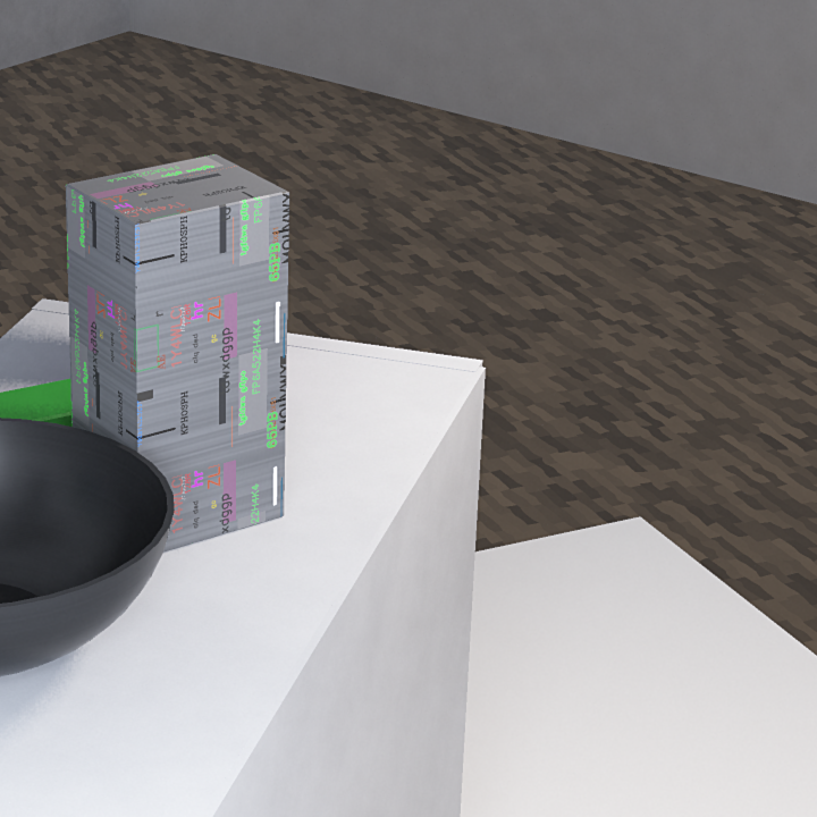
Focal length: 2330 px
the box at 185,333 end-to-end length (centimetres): 18
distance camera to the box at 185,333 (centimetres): 104
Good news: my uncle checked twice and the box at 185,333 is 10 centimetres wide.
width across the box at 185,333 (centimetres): 10
